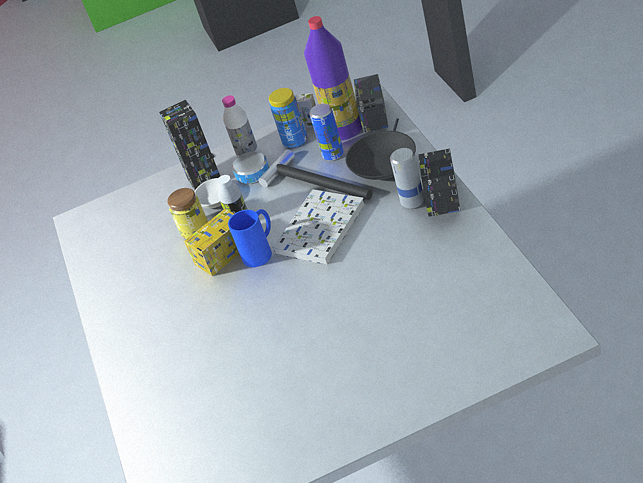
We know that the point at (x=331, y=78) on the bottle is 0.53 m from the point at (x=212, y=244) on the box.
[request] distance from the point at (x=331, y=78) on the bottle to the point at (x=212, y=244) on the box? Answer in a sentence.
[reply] Measured in 3D, the distance from the point at (x=331, y=78) on the bottle to the point at (x=212, y=244) on the box is 0.53 m.
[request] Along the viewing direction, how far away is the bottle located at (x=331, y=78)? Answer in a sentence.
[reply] The camera is separated from the bottle located at (x=331, y=78) by 2.54 m.
